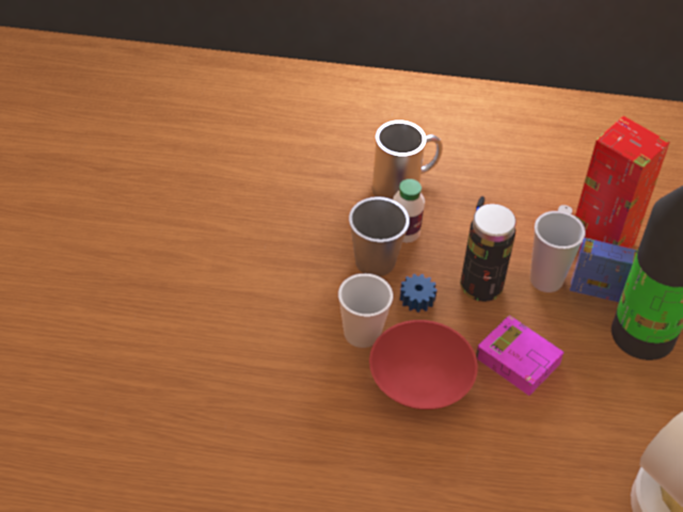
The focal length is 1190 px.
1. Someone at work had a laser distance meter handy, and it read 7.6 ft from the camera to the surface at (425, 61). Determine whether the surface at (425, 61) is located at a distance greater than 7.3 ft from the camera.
yes
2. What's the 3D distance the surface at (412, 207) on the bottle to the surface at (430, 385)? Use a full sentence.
A string stretched from the surface at (412, 207) on the bottle to the surface at (430, 385) would measure 1 ft.
